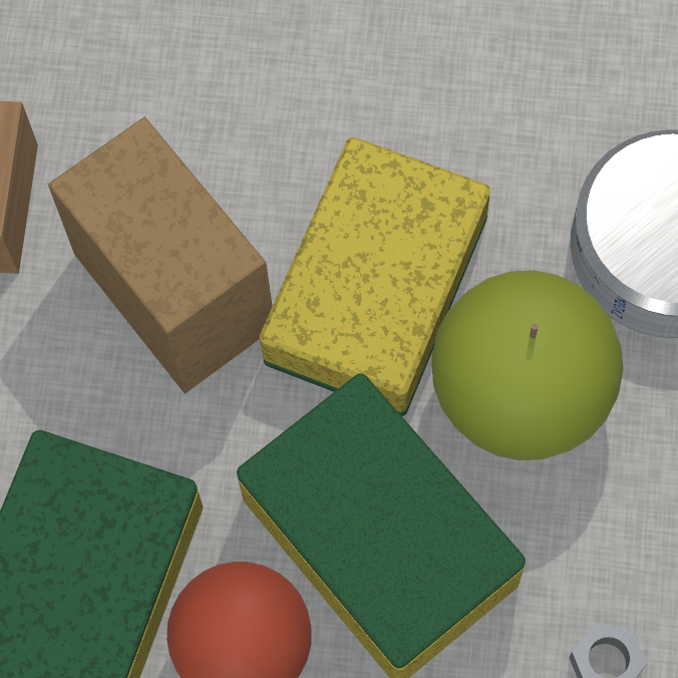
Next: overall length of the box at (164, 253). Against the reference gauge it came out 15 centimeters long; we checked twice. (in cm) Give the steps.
Physical size ≈ 15.0 cm, as given
Answer: 15.0 cm
